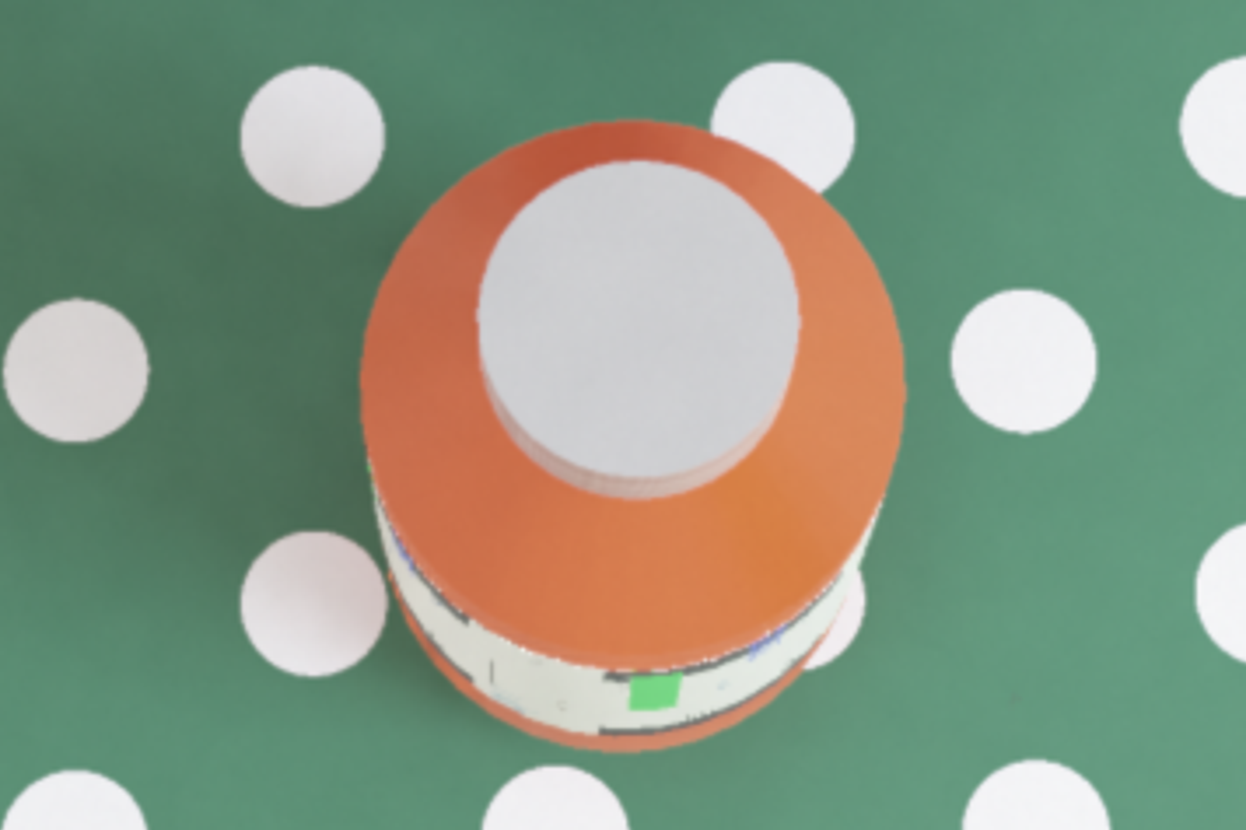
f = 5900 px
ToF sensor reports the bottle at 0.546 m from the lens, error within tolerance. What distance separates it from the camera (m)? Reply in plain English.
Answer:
The distance from the camera to the bottle is 0.546 m.
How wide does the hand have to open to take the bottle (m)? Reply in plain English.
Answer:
The true width of the bottle is 0.052 m.
